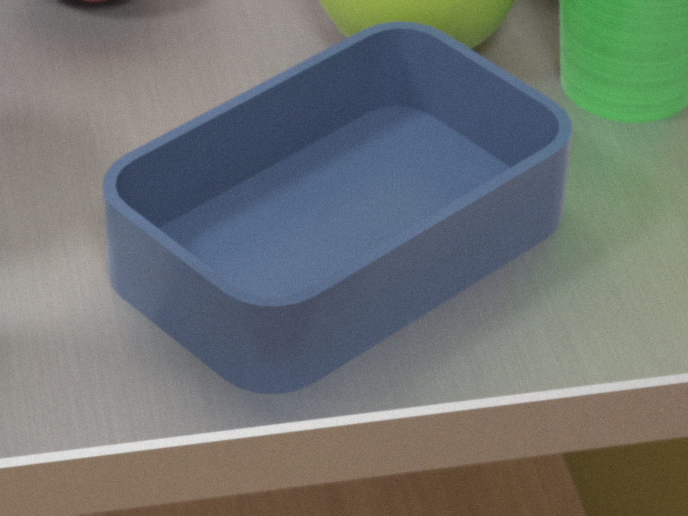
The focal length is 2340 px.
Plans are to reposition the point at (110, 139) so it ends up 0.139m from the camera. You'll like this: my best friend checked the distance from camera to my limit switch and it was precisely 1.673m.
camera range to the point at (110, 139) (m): 0.862
